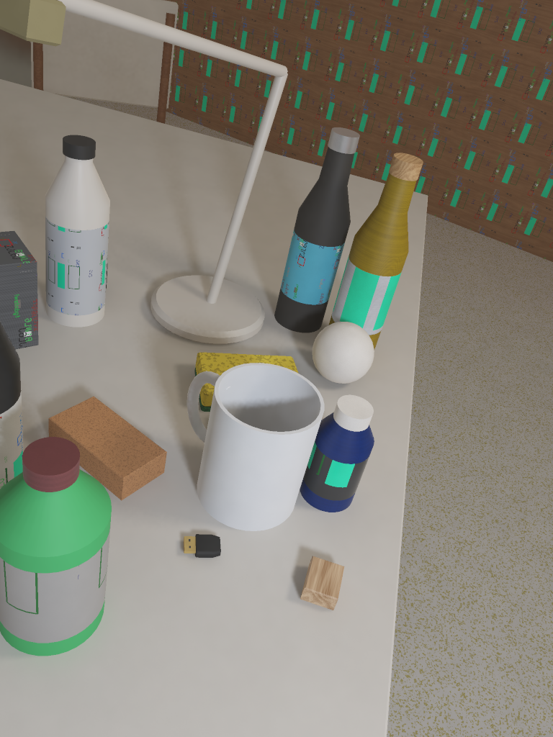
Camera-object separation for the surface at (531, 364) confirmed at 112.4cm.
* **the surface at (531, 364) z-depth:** 112.4cm
